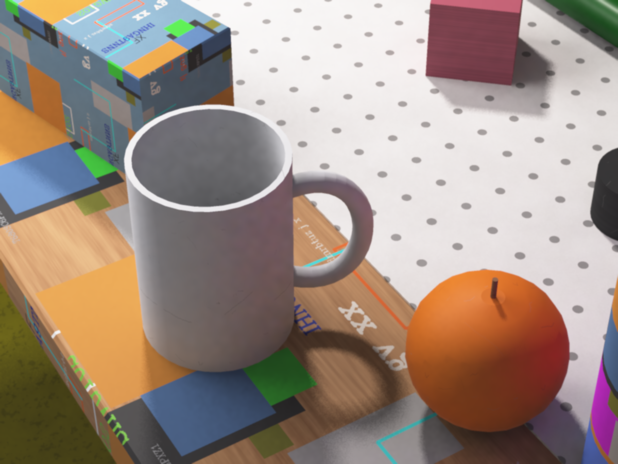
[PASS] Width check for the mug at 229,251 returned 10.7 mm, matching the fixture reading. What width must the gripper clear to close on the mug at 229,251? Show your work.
10.7 mm can't be right, so I'll go by the picture.
Depth: about 64.8 cm
Edge pixels: (133, 247), (372, 220)
Span in the image = sqrt((372 - 133)^2 + (247 - 220)^2) = 241 px
Focal length: about 1450 px
Real span = depth * span in the image / focal length = 64.8 * 241 / 1450 = 10.8 cm
